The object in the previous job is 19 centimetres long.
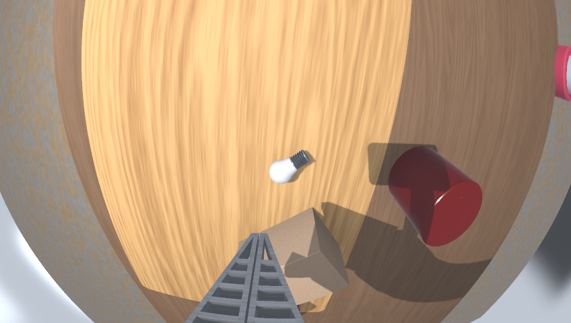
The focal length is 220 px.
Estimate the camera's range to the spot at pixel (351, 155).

Around 18.8 centimetres.

